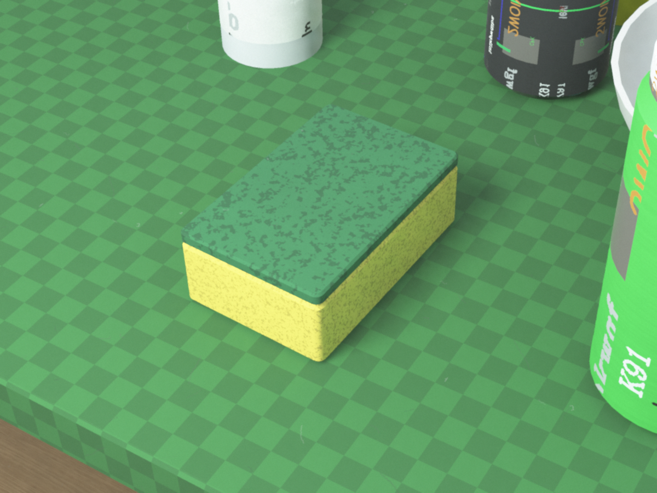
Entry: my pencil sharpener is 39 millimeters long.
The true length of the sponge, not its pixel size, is 113 millimeters.
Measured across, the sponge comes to 78 millimeters.
